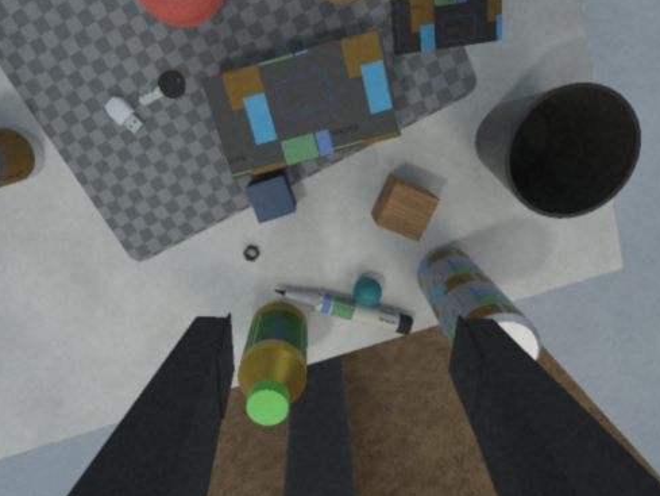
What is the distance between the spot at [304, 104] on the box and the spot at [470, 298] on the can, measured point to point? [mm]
About 182 mm
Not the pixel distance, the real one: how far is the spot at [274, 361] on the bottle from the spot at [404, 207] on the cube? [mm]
About 157 mm
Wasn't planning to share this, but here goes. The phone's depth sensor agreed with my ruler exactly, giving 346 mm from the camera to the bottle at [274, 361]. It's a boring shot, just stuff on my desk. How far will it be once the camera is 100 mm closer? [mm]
246 mm
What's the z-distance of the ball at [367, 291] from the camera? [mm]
About 400 mm
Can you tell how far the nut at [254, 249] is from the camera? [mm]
About 402 mm
